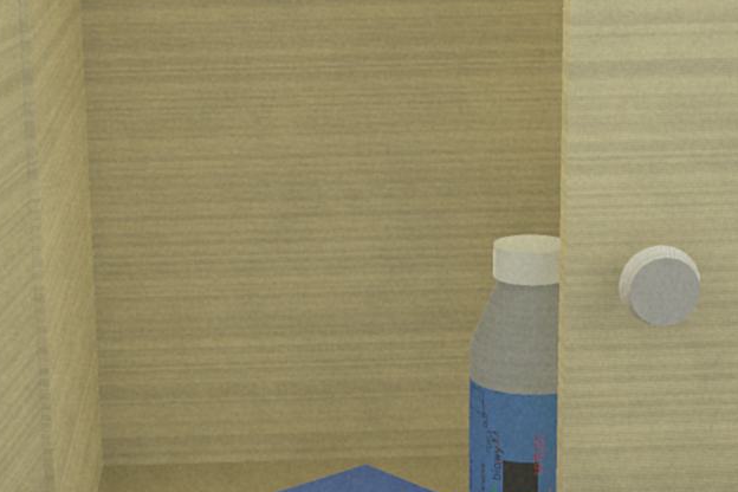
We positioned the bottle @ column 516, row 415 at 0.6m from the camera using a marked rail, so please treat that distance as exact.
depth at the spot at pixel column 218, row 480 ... 0.704m
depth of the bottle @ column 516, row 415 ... 0.6m
